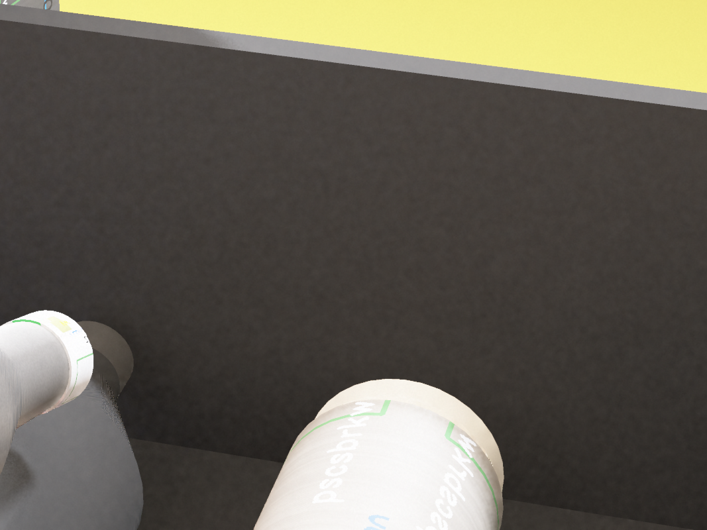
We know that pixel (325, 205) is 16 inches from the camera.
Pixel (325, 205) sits 16 inches from the camera.
